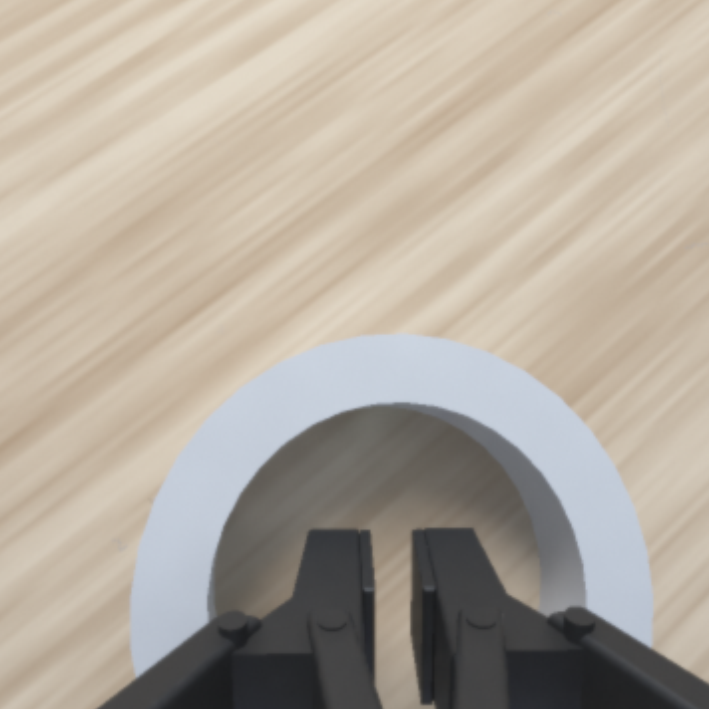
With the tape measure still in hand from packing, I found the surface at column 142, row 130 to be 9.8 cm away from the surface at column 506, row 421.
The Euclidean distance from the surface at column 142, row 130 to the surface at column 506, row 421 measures 9.8 cm.
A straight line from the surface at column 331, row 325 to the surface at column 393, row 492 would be 3.7 cm long.
